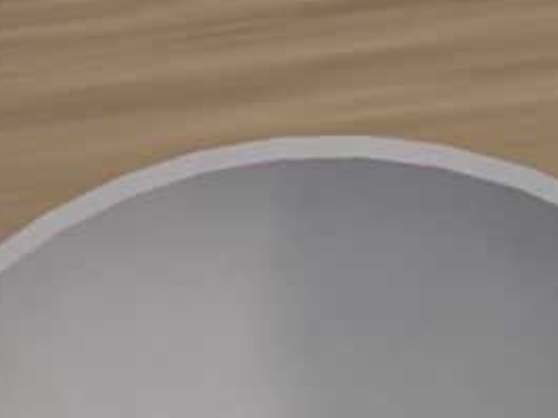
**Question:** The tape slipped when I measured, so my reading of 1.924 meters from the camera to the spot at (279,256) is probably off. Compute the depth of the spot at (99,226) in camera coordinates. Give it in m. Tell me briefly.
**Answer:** The depth at the spot at (99,226) is 0.115 meters.

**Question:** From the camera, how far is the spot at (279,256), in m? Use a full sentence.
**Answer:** The distance from the camera to the spot at (279,256) is 0.124 meters.

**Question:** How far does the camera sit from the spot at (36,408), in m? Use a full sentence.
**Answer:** The z-distance from the camera to the spot at (36,408) is 0.118 meters.

